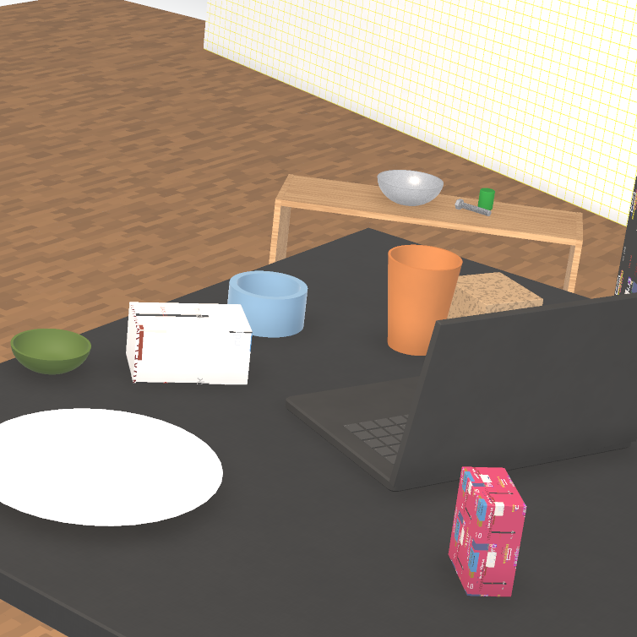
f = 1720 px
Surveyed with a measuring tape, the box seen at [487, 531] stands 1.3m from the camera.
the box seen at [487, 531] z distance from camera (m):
1.3
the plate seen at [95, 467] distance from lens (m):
1.47
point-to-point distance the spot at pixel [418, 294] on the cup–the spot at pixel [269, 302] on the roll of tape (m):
0.15
